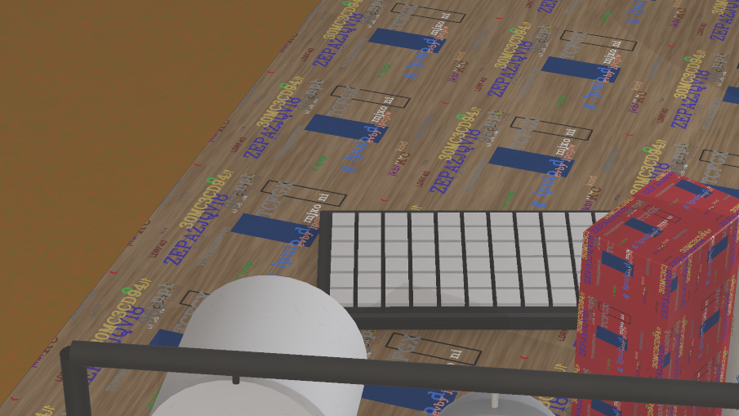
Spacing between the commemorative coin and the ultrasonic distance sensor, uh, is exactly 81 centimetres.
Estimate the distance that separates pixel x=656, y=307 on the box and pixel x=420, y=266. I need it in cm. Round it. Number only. 27
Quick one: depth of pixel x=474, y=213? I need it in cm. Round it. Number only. 150
